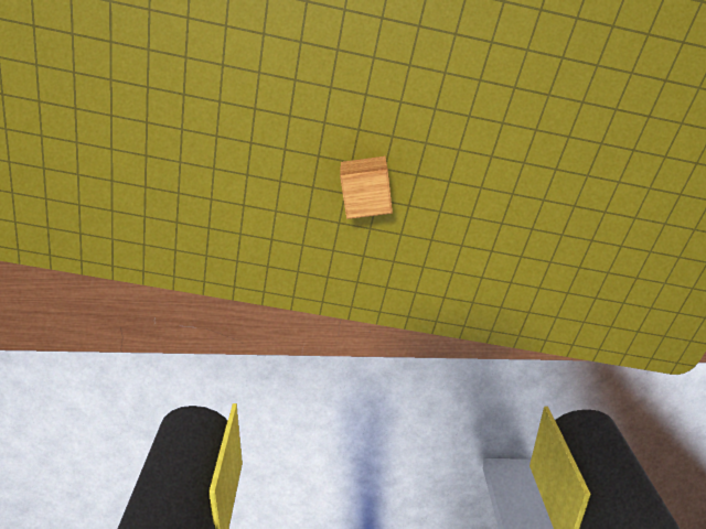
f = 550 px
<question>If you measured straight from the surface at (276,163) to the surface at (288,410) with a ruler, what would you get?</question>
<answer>142.4 cm</answer>
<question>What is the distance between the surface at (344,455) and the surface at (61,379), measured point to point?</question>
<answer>91.2 cm</answer>
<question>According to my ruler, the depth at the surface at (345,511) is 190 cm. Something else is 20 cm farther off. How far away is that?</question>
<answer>210 cm</answer>
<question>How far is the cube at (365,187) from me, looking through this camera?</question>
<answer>35.4 cm</answer>
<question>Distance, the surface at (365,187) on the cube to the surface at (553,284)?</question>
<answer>17.6 cm</answer>
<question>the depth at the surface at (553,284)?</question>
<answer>42.5 cm</answer>
